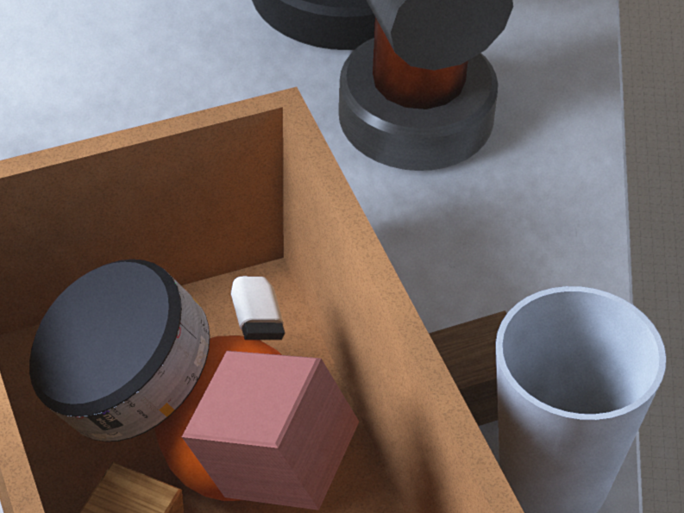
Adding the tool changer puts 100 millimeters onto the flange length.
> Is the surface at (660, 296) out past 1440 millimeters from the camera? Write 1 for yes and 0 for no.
1
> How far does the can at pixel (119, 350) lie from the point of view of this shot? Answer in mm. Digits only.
790
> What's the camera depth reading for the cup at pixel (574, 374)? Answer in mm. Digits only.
851
